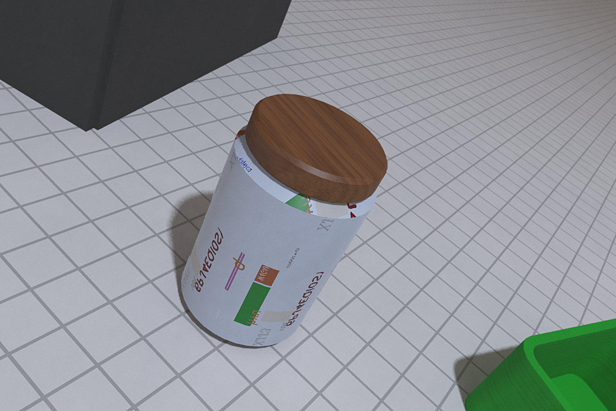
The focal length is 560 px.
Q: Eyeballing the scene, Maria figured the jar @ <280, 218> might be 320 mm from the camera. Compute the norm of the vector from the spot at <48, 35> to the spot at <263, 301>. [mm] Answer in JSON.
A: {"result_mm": 238}
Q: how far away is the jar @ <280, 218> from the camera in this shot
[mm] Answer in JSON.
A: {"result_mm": 252}
